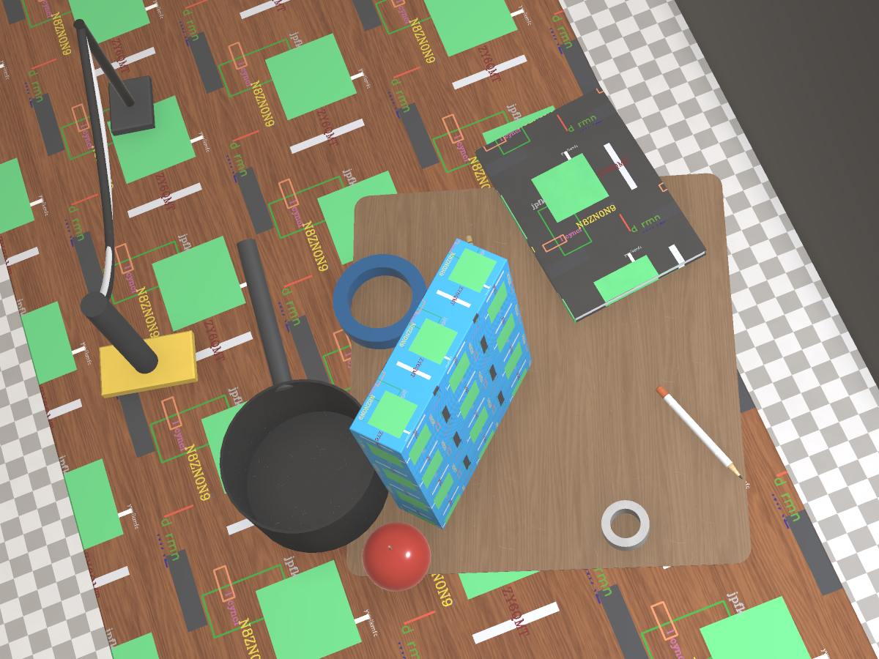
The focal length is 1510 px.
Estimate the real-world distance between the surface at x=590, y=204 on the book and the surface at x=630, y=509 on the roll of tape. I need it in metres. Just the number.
0.37
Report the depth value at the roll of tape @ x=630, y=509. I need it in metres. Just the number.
1.6
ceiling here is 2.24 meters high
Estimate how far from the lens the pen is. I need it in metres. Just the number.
1.63
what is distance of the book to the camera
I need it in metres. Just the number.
1.75
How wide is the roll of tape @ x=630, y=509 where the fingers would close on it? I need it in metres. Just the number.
0.05
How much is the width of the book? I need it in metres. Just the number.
0.17
